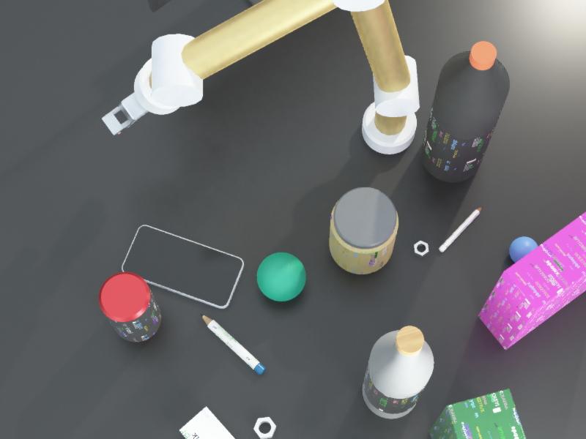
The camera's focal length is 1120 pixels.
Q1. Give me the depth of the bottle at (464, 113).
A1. It's 1.38 m away.

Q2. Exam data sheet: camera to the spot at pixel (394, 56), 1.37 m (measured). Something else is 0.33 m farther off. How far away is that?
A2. That comes to 1.7 m.

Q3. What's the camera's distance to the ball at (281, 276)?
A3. Depth: 1.49 m.

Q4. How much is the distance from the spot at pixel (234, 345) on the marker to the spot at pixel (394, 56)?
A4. It comes to 0.45 m.

